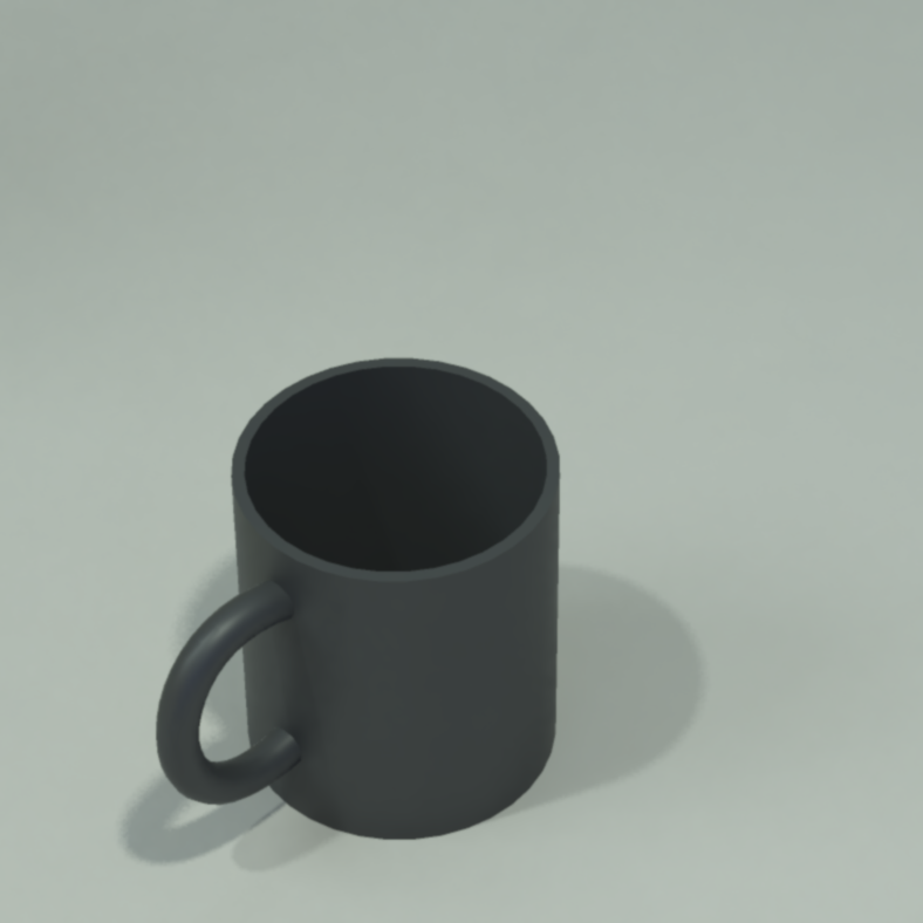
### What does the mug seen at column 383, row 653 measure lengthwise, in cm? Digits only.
11.3

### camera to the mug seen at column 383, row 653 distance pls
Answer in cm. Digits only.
82.4

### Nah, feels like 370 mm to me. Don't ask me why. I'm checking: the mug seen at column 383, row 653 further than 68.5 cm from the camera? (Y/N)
Y

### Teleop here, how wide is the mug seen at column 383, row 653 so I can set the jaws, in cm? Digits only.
7.6

